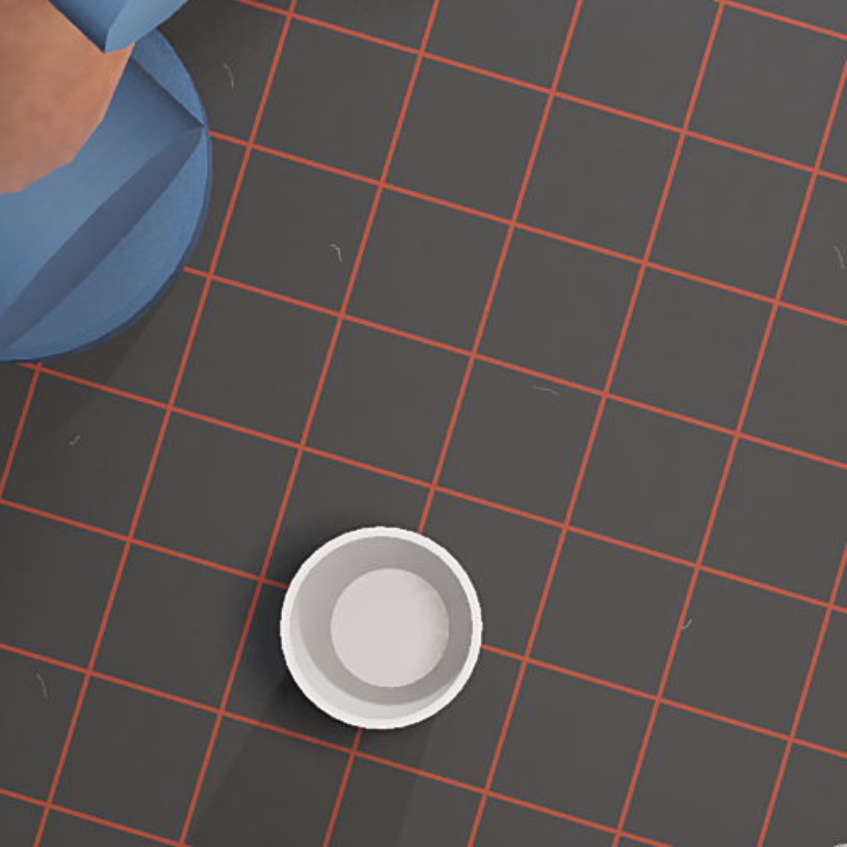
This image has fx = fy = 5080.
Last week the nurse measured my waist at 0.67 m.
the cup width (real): 0.07 m
